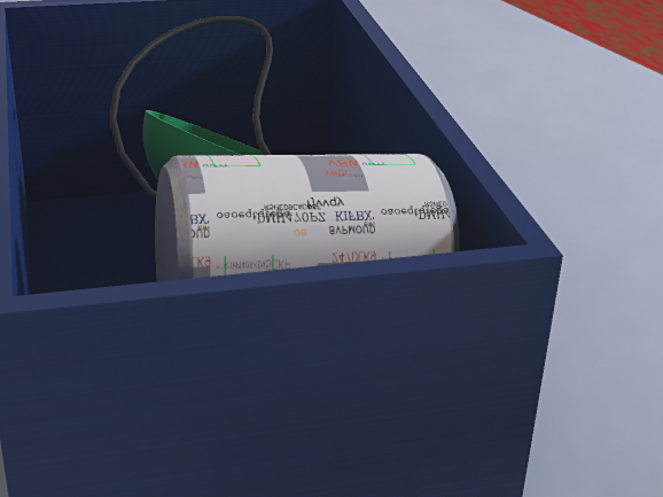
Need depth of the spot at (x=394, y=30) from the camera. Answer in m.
0.94
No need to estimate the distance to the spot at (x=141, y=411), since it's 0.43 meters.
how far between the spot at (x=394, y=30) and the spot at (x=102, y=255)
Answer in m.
0.44
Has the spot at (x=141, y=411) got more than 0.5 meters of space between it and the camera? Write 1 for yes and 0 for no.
0
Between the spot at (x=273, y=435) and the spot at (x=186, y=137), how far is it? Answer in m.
0.18
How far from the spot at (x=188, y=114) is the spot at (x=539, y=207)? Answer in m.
0.23
